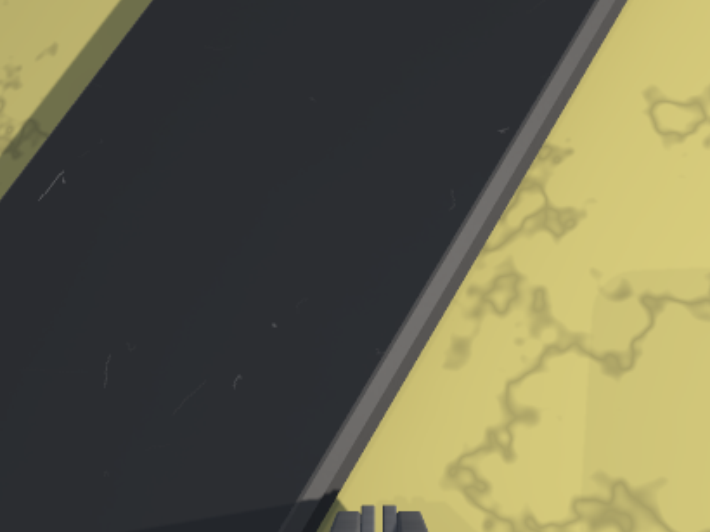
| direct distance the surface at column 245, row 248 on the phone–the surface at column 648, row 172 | 6 centimetres |
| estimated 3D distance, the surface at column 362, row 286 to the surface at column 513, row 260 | 2 centimetres |
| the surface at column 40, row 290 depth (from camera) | 11 centimetres |
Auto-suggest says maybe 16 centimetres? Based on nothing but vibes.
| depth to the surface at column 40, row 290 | 11 centimetres |
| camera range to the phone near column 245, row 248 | 10 centimetres |
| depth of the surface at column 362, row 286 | 10 centimetres |
